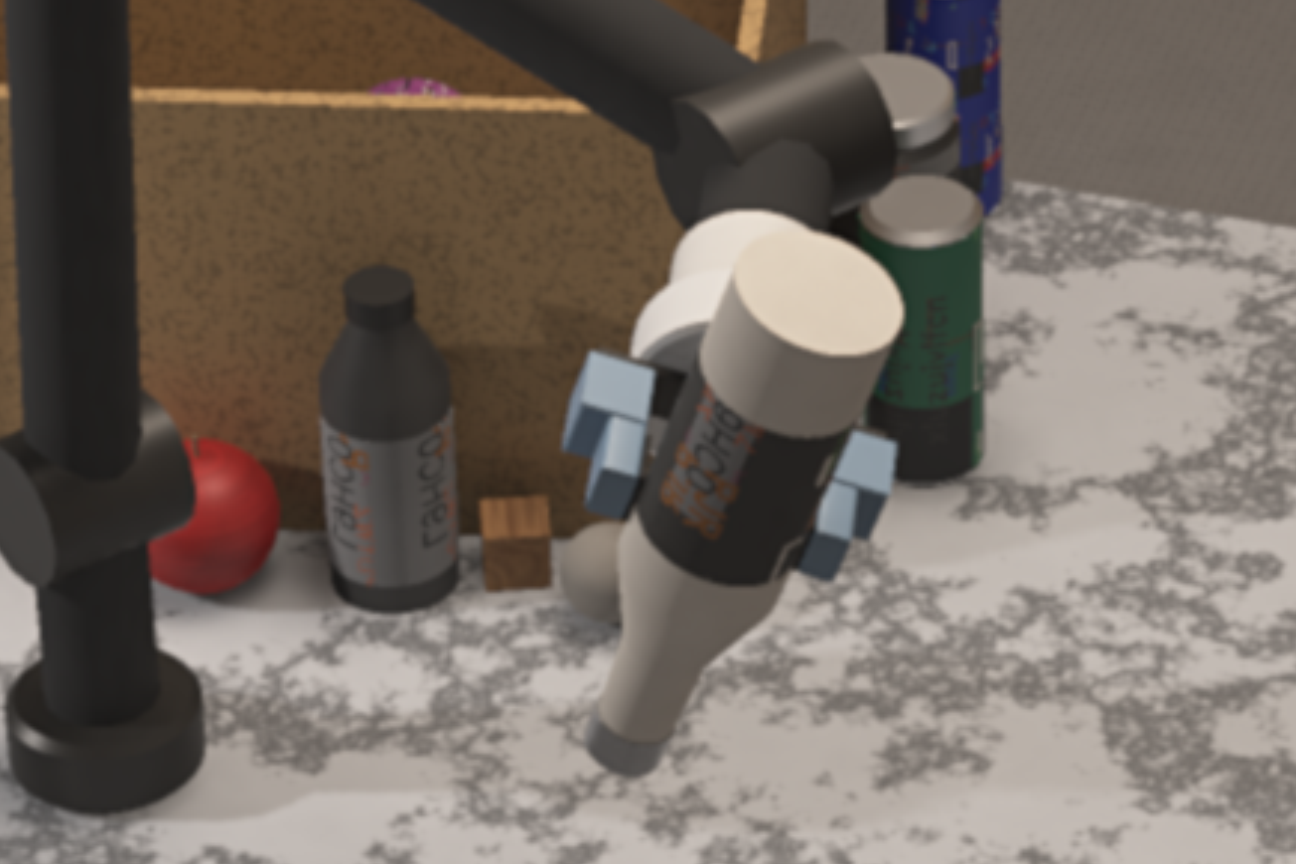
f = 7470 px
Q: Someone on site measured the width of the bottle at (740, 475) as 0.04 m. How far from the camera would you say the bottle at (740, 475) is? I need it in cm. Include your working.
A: Real span ≈ 4.0 cm (your figure)
Opposite edges: (648, 473), (801, 539)
Span in pixels = sqrt((801 - 648)^2 + (539 - 473)^2) = 167 px
Distance from the camera = focal length * real span / span in pixels = 7470 * 4.0 / 167 = 178.9 cm
